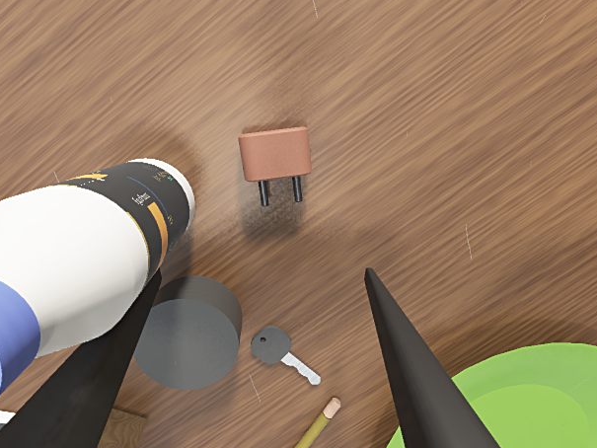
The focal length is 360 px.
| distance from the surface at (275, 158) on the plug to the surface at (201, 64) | 0.066 meters |
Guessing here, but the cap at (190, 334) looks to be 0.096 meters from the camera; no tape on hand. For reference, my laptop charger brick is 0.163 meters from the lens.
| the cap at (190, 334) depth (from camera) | 0.201 meters |
